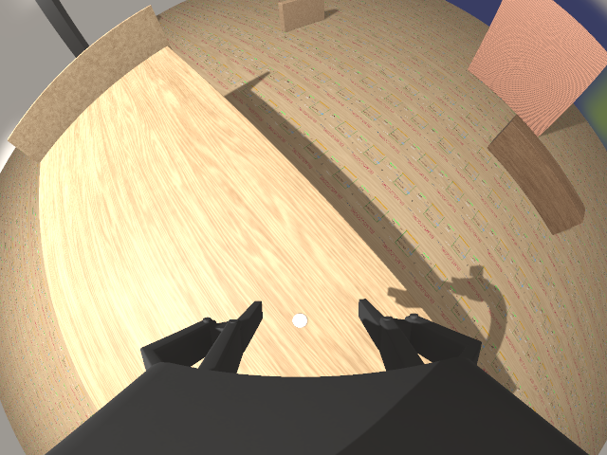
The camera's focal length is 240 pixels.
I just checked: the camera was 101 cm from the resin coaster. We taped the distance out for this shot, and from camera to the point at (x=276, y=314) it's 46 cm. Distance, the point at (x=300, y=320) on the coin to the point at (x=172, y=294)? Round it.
30 cm
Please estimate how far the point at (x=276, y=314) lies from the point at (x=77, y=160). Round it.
98 cm
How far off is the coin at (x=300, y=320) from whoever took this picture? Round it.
45 cm
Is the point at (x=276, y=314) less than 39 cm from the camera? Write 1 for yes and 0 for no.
0
